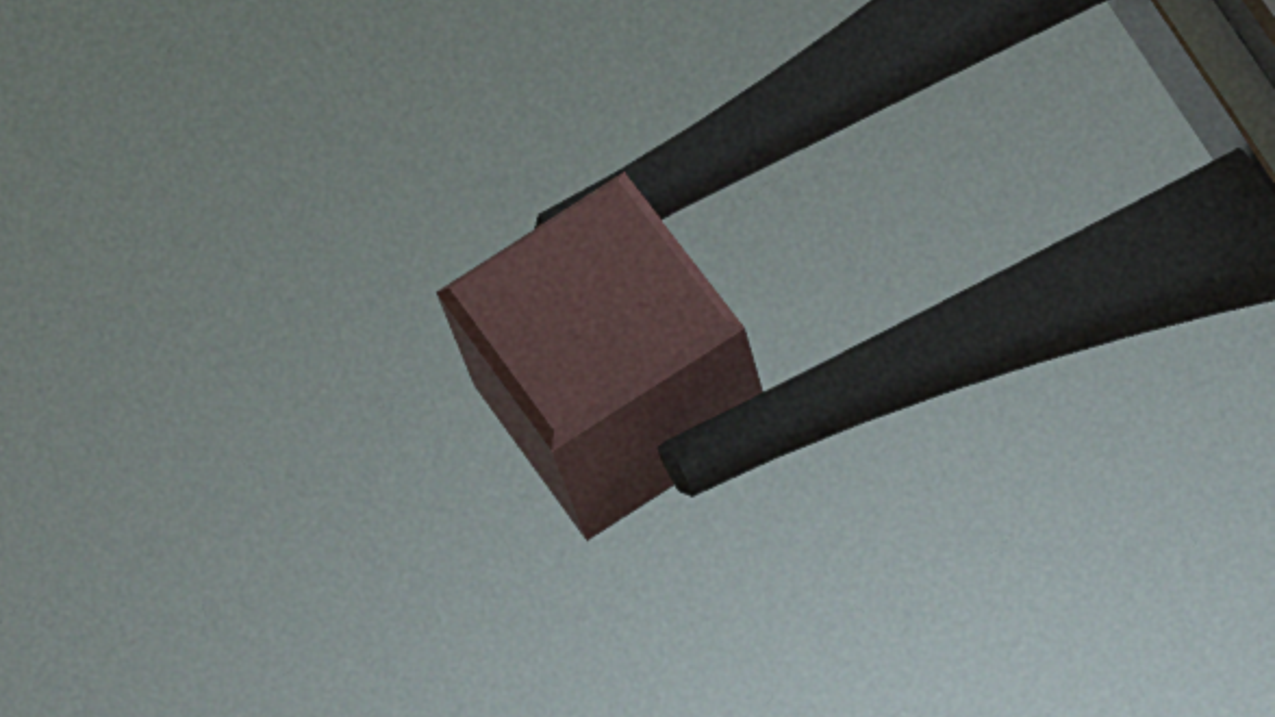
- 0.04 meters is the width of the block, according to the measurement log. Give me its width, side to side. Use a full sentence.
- Measured across, the block comes to 0.04 meters.
